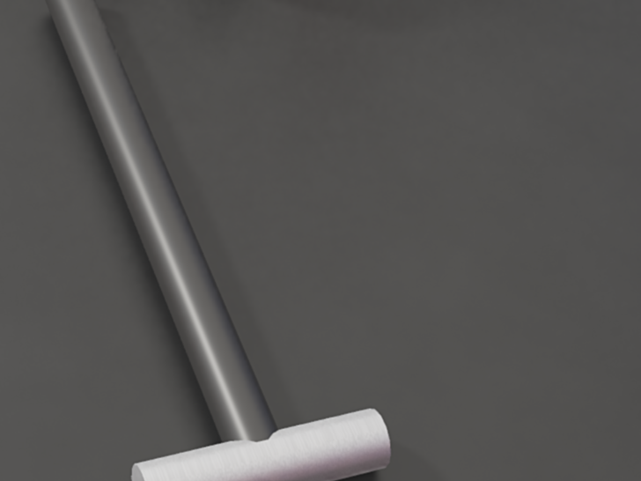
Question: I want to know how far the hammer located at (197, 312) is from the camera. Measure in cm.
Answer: 74.1 centimeters

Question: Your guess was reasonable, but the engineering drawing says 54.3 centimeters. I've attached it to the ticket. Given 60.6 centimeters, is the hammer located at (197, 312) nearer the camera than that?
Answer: Yes

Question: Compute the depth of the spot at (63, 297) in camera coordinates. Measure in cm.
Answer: 56 centimeters

